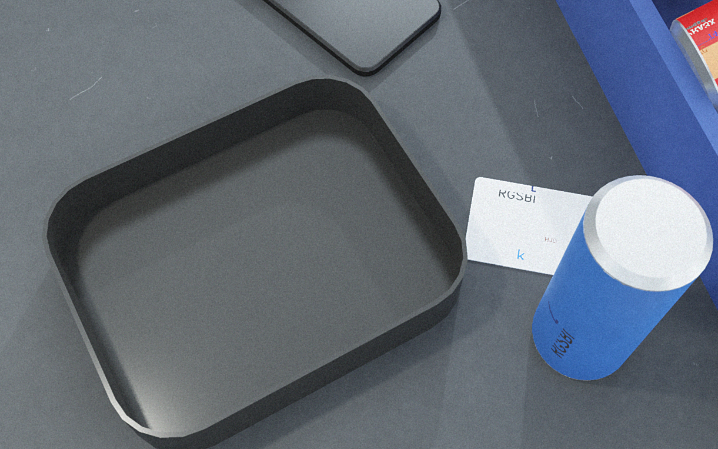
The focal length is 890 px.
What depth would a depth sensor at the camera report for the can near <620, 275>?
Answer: ~360 millimeters
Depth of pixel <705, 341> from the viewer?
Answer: ~485 millimeters
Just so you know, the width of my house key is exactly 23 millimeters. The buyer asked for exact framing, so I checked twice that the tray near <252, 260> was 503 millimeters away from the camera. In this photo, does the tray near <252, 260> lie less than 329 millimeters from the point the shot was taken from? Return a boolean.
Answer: false
